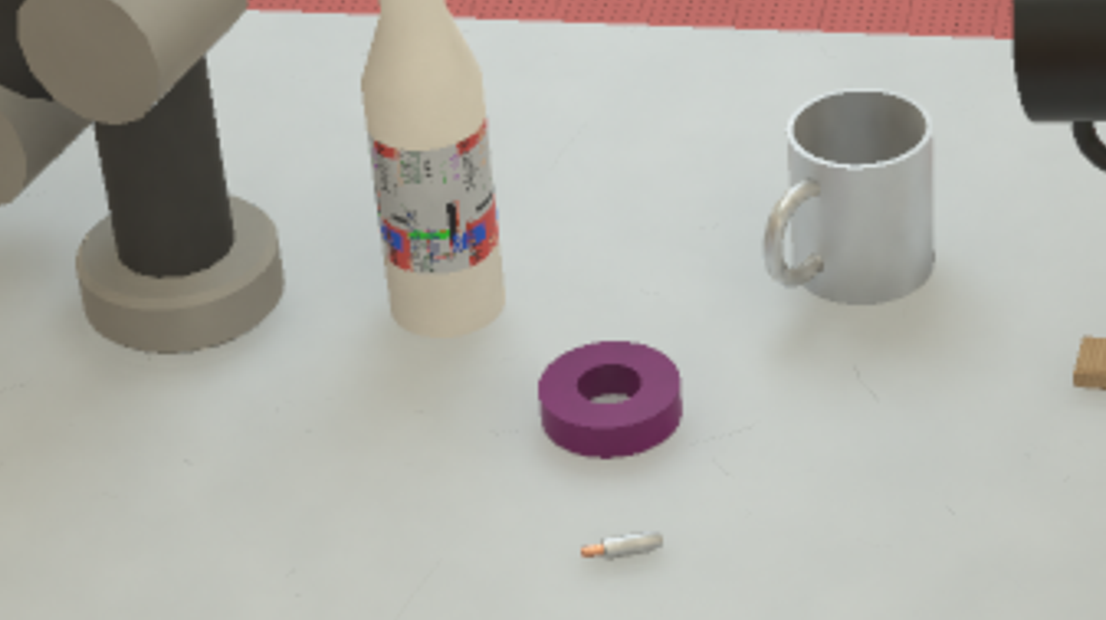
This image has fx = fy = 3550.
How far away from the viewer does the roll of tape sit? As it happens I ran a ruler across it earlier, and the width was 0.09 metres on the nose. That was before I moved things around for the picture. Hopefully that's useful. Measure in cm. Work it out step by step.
Real span ≈ 9.0 cm (as stated)
Opposite edges: (539, 400), (680, 400)
Span in pixels = 680 − 539 = 141 px
Distance from the camera = focal length × real span ÷ span in pixels = 3550 × 9.0 ÷ 141 = 226.6 cm
